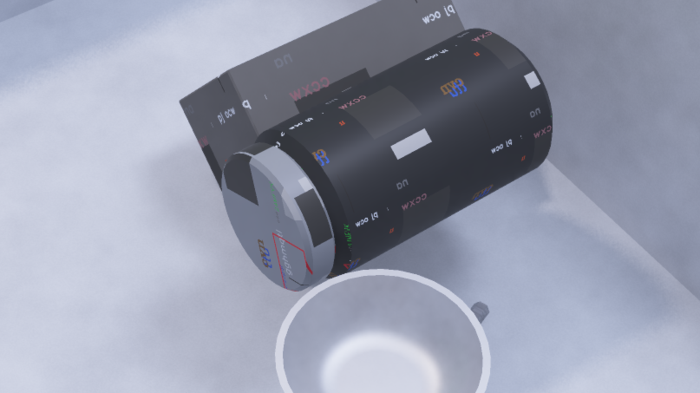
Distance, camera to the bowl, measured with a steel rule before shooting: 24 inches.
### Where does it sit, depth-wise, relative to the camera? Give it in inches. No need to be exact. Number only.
24

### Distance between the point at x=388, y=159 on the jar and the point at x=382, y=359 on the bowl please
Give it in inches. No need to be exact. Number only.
3

